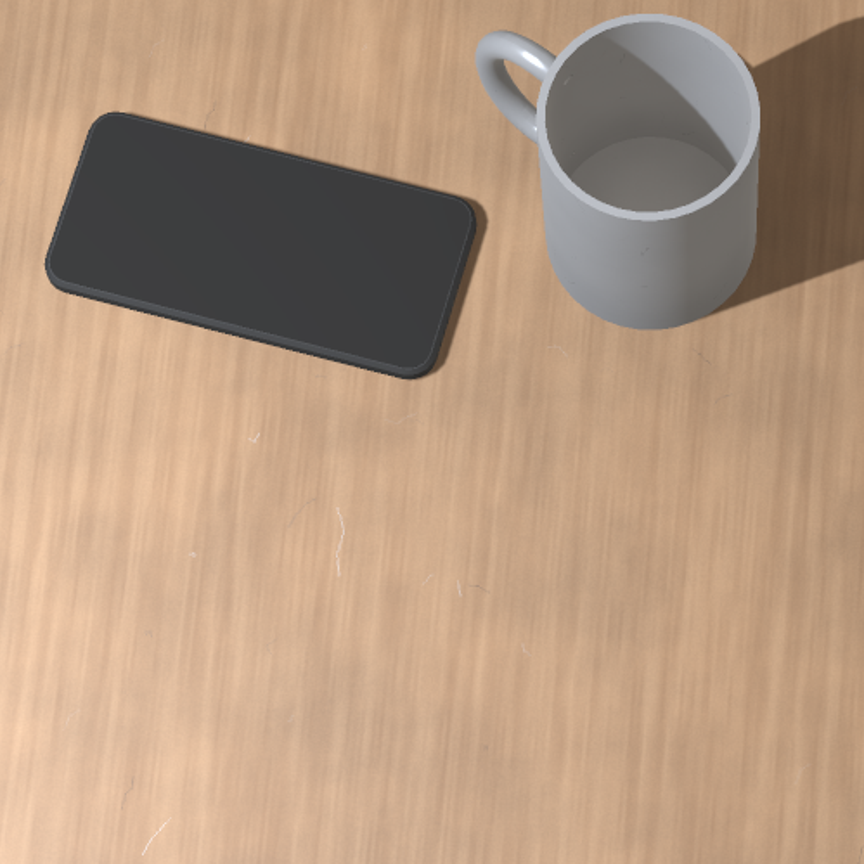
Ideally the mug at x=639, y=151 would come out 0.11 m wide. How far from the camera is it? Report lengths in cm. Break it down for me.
Physical size ≈ 8.1 cm
Endpoints: (542, 196), (758, 113)
Apparent size = sqrt((758 - 542)^2 + (196 - 113)^2) = 231 px
Focal length ≈ 4650 px
Depth = focal length * physical size / apparent size = 4650 * 8.1 / 231 = 163.1 cm
